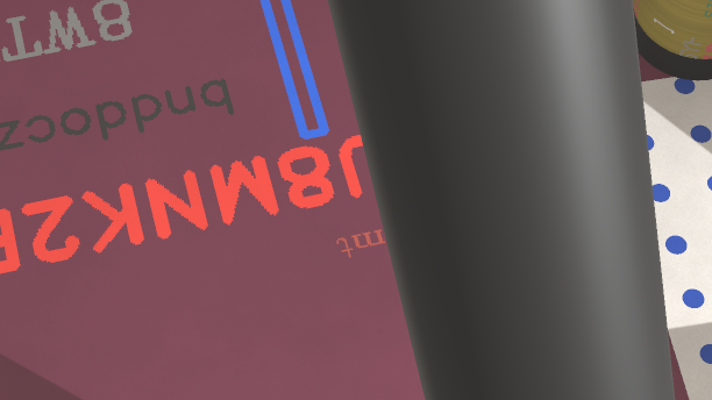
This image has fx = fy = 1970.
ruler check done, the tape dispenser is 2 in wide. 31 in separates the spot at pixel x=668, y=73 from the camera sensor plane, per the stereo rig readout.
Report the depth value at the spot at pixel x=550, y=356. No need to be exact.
16 in
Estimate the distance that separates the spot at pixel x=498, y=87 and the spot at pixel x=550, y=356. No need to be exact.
3 in
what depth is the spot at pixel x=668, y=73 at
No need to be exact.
31 in
